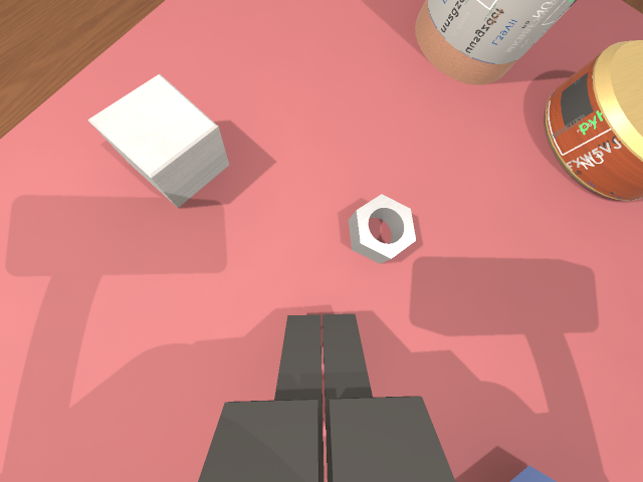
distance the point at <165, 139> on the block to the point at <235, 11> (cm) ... 10.7
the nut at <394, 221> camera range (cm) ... 13
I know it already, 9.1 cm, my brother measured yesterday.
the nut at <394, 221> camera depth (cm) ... 9.1
